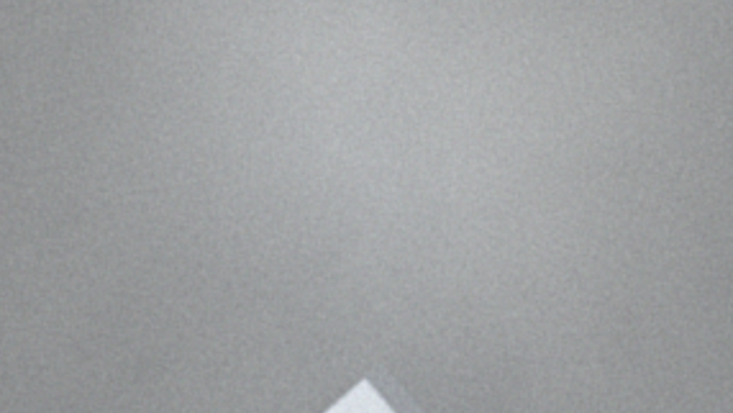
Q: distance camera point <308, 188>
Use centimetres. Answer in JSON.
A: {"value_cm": 17.3}
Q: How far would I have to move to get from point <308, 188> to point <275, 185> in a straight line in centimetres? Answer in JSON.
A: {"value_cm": 0.9}
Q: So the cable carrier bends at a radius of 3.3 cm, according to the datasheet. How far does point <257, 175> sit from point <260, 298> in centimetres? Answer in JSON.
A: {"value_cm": 3.4}
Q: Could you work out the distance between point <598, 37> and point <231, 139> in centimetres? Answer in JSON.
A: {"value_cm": 10.4}
